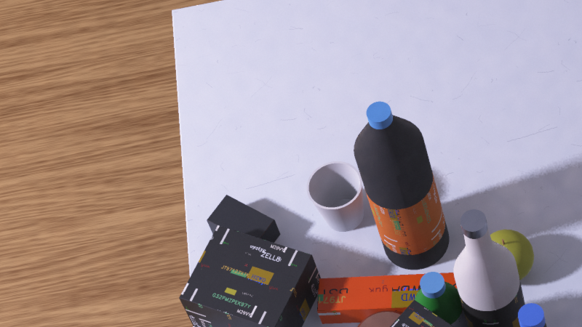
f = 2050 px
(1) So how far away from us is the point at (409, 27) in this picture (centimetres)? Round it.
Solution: The point at (409, 27) is at a depth of 291cm.
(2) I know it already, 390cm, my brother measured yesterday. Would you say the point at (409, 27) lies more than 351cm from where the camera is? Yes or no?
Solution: Yes
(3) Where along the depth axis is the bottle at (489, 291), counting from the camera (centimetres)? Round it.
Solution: Relative to the camera, the bottle at (489, 291) sits at a depth of 327cm.
